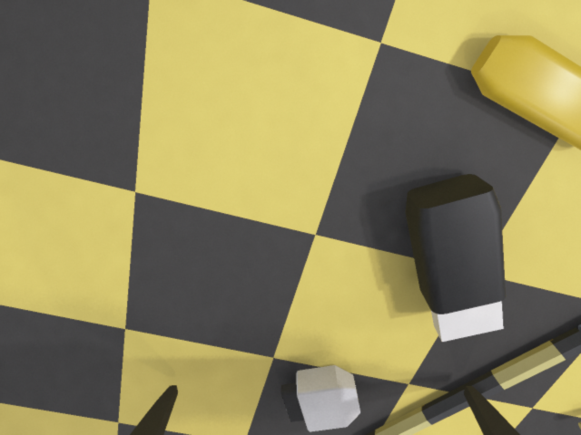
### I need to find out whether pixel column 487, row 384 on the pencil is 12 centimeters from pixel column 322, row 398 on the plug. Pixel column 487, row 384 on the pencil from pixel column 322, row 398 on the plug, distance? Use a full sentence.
The 3D distance between pixel column 487, row 384 on the pencil and pixel column 322, row 398 on the plug comes to 6.1 centimeters.

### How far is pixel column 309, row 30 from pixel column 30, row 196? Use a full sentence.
In the real scene, pixel column 309, row 30 and pixel column 30, row 196 are separated by 9.1 centimeters, point to point.

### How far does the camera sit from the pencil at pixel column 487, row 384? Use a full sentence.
Along the camera's viewing axis, the pencil at pixel column 487, row 384 is 12.7 centimeters out.

